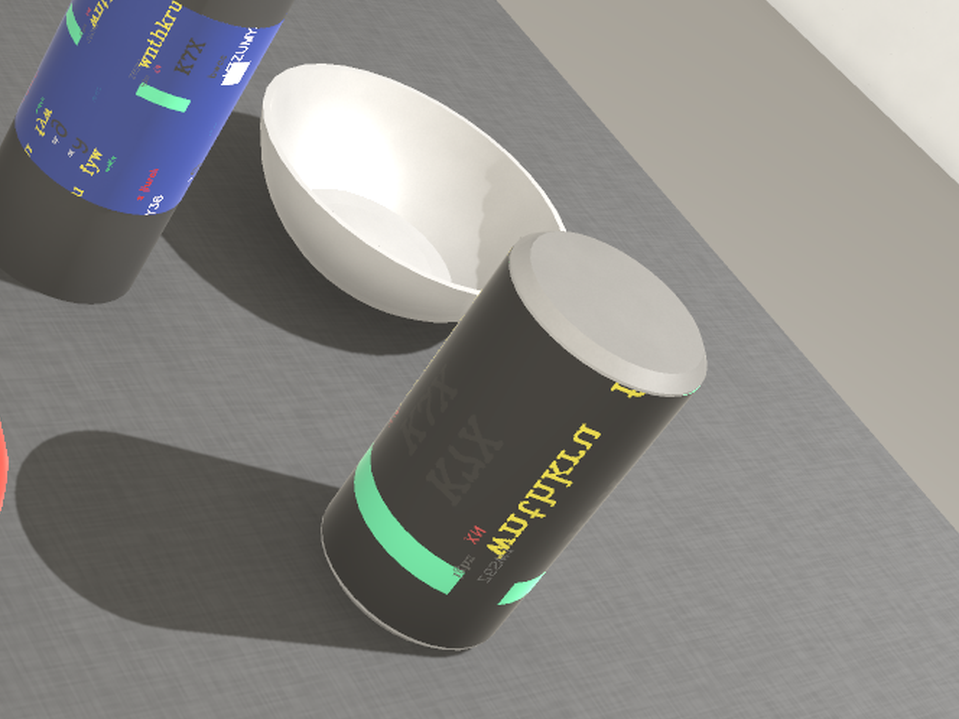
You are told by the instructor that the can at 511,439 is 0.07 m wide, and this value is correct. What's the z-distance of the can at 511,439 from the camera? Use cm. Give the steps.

Actual size = 7.0 cm (given)
Opposite edges: (422, 372), (594, 513)
Size in the image = √((594 - 422)² + (513 - 372)²) = 222 px
Focal length ≈ 1860 px
Distance = focal length × actual size / size in the image = 1860 × 7.0 / 222 = 58.6 cm
